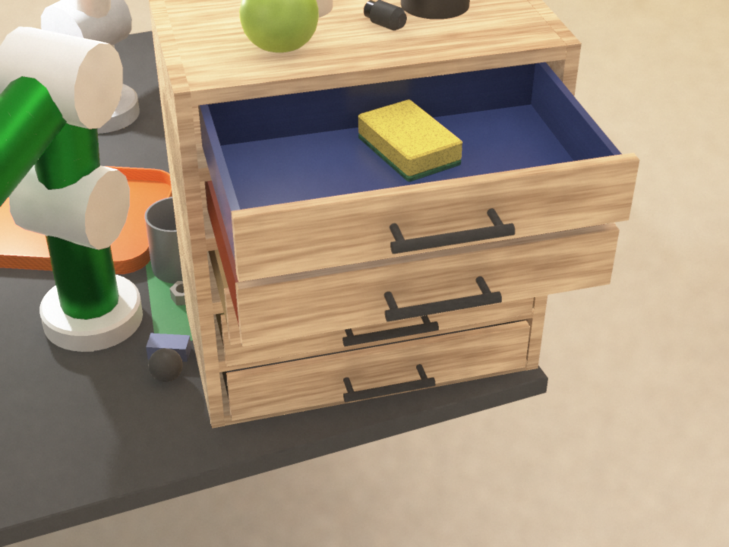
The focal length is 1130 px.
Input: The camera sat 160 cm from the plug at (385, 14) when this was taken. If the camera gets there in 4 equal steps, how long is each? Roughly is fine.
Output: 40 cm
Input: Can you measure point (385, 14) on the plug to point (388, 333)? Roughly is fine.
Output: 48 cm
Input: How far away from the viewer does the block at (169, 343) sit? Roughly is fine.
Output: 198 cm
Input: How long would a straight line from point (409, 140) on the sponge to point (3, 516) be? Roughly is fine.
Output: 84 cm
